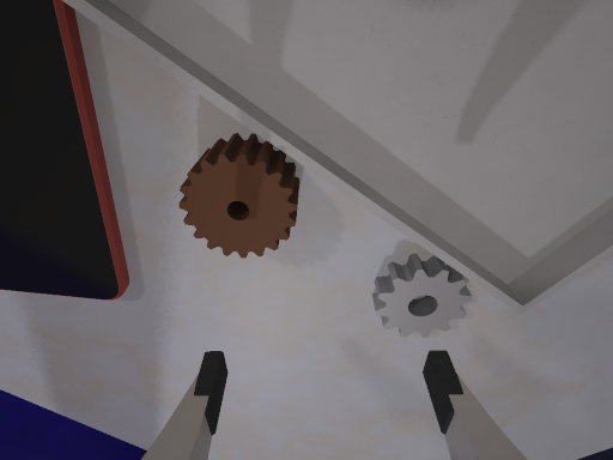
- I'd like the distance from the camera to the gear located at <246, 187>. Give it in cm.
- 11.5 cm
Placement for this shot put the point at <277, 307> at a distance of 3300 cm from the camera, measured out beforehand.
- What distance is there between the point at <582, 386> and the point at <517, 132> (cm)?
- 17.4 cm
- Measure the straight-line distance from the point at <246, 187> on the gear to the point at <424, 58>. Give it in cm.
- 7.1 cm
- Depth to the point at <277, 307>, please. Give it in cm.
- That 3300 cm doesn't fit this picture. I'd estimate 17.5 cm.
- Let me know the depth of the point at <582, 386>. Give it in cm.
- 20.3 cm
